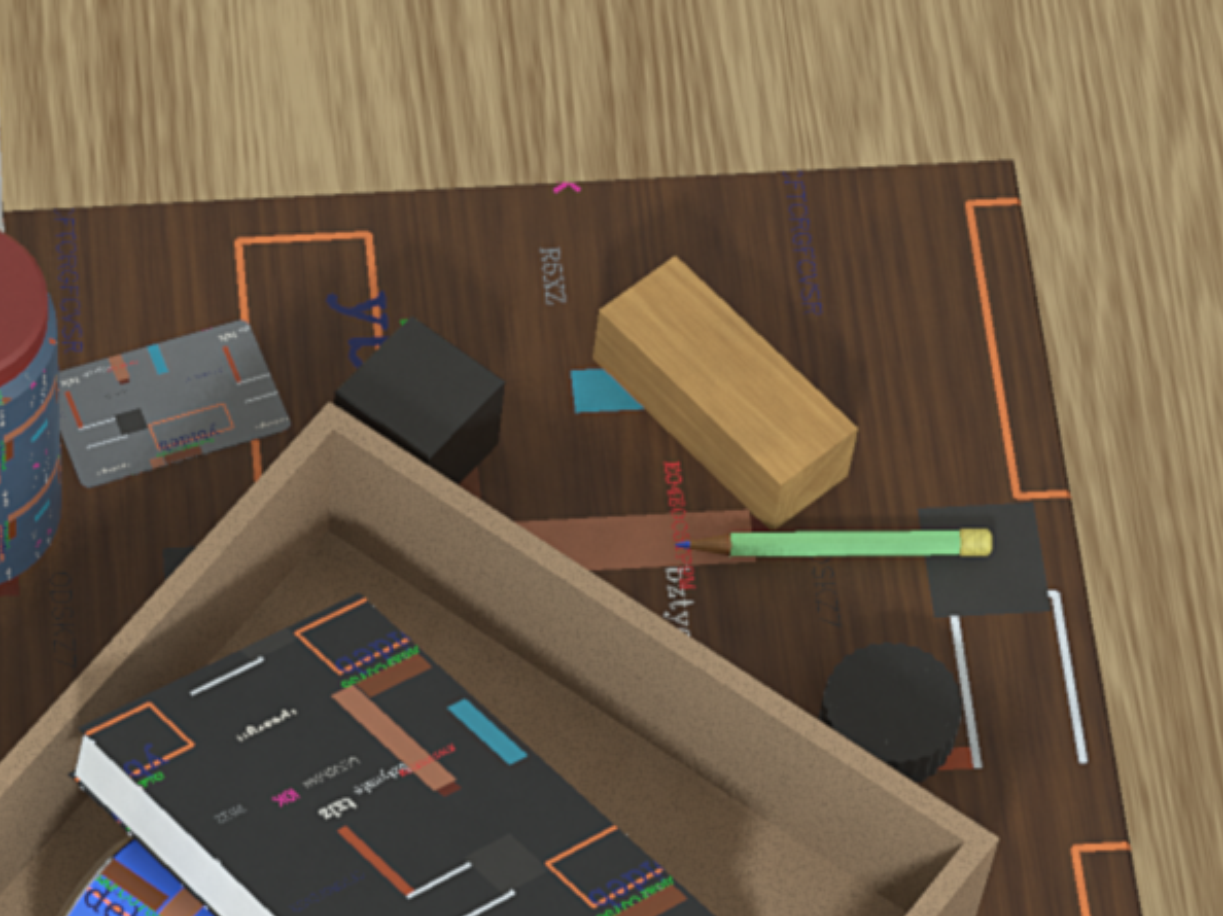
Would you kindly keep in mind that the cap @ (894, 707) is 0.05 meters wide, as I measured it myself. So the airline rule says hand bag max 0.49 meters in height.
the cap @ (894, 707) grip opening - 0.05 meters
